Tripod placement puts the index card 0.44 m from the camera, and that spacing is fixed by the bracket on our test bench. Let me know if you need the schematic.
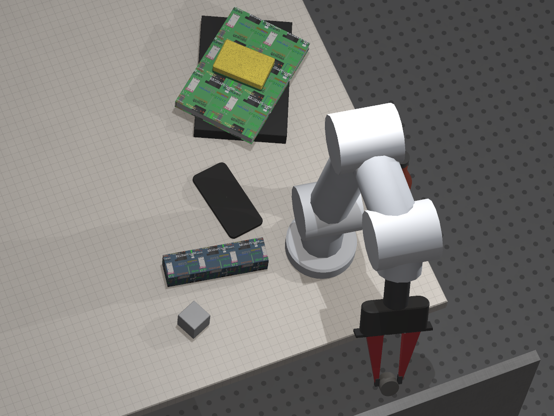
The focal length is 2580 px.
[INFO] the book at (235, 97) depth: 4.9 m
